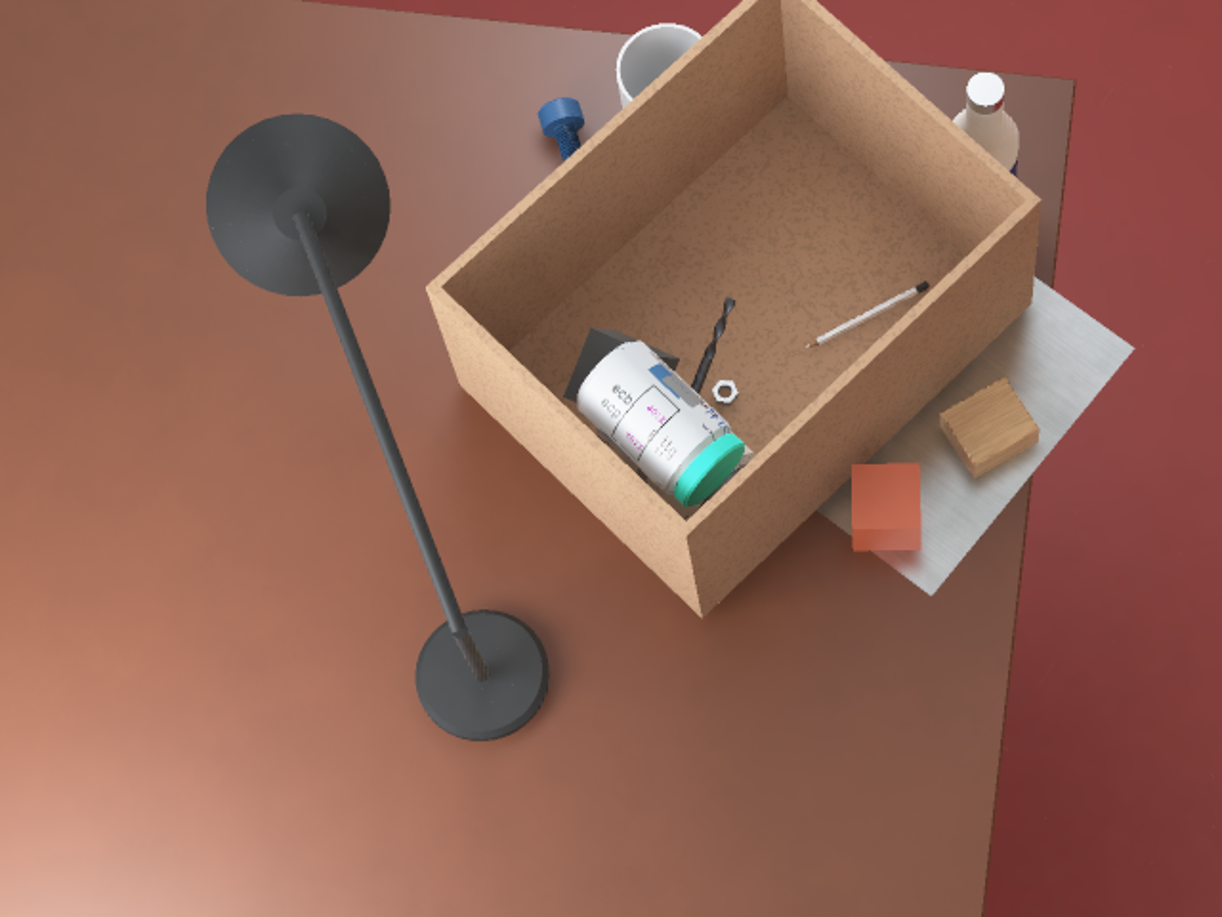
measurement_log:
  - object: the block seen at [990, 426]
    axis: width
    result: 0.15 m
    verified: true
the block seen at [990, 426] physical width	0.15 m
